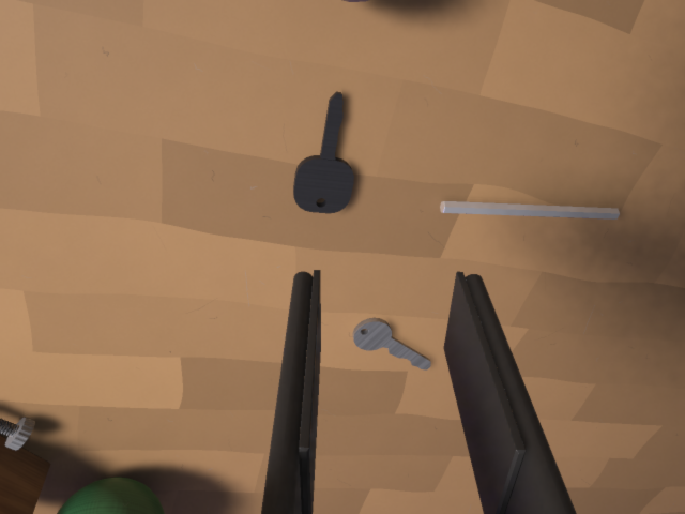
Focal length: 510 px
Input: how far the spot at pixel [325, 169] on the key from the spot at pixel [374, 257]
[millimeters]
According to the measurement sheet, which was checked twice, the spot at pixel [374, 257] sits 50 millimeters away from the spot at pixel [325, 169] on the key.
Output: 50
